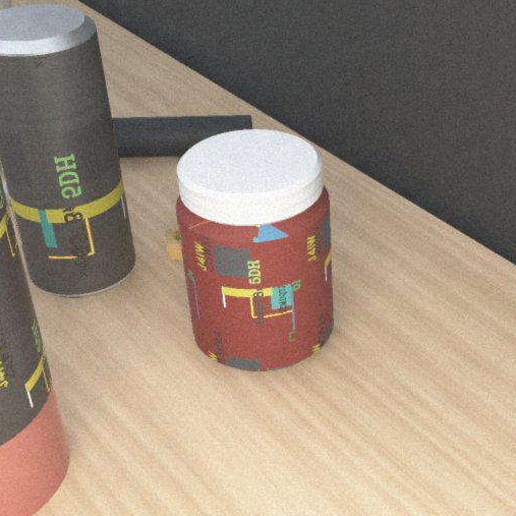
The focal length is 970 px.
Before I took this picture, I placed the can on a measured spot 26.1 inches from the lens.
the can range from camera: 26.1 inches.
